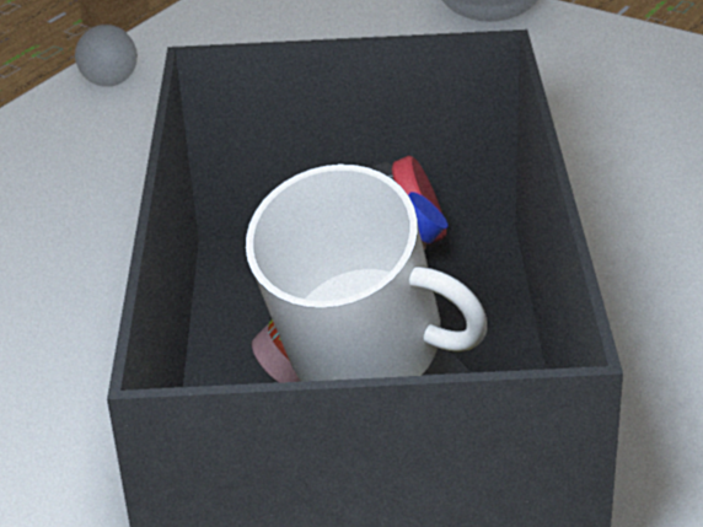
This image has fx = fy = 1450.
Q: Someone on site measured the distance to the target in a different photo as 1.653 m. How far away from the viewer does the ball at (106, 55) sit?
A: 1.305 m
